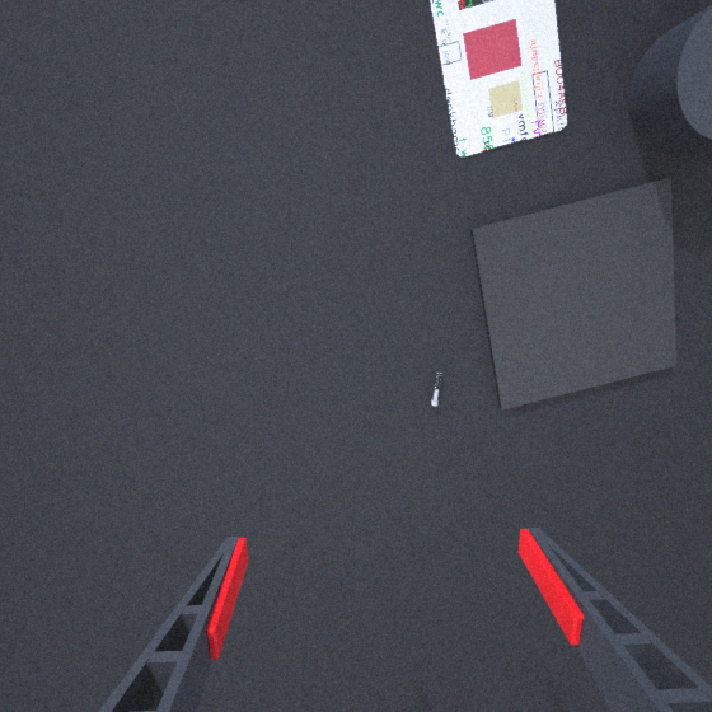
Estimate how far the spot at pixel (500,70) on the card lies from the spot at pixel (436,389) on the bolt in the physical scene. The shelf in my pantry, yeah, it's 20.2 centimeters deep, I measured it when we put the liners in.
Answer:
The distance from the spot at pixel (436,389) on the bolt to the spot at pixel (500,70) on the card is 15.6 centimeters.
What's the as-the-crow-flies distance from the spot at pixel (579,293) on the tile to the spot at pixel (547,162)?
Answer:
From the spot at pixel (579,293) on the tile to the spot at pixel (547,162) it is 6.8 centimeters.
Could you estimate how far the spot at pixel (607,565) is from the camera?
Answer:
In camera coordinates, the spot at pixel (607,565) has a depth of 27.2 centimeters.
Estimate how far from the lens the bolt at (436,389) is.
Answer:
Seen from the camera, the bolt at (436,389) lies at a depth of 22.6 centimeters.
